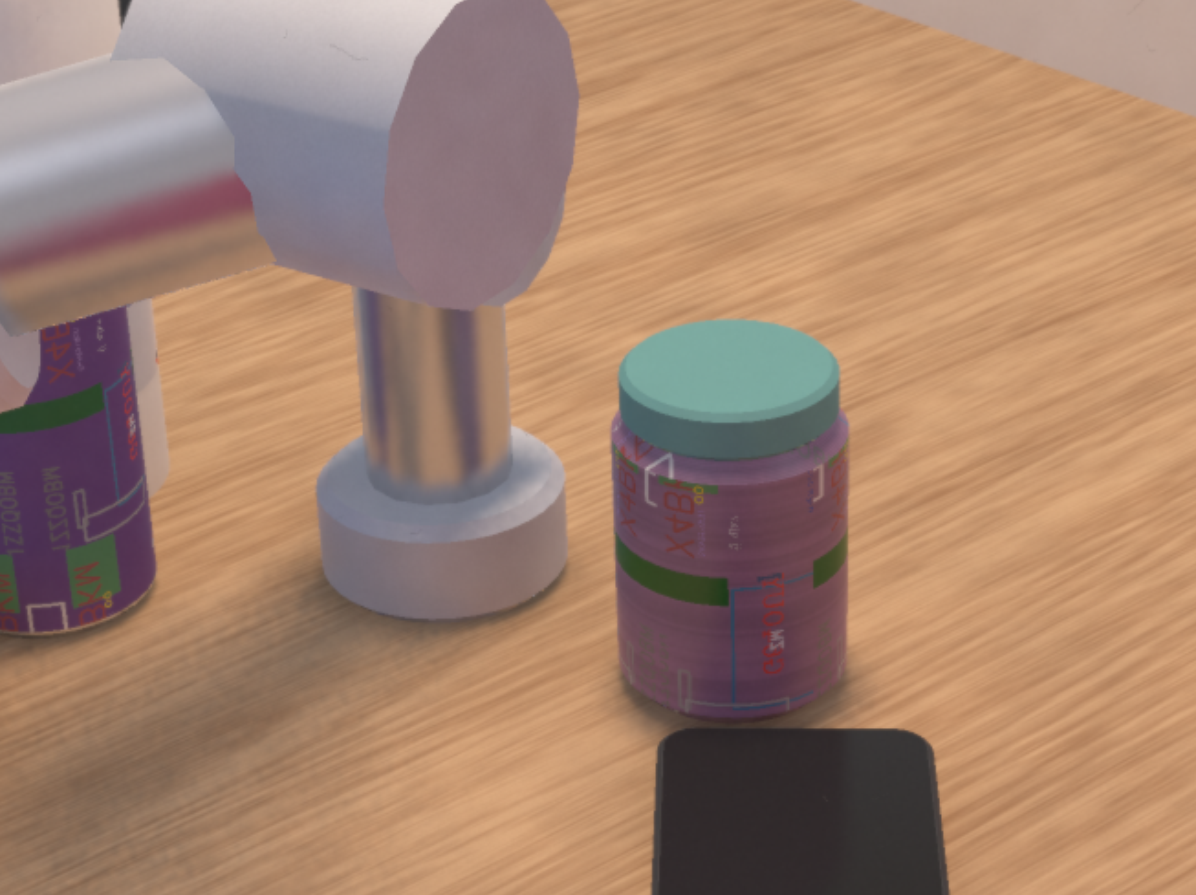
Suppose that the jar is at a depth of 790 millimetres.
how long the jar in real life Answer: 115 millimetres
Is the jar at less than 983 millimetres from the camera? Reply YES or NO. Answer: YES
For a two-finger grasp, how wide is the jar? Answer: 65 millimetres
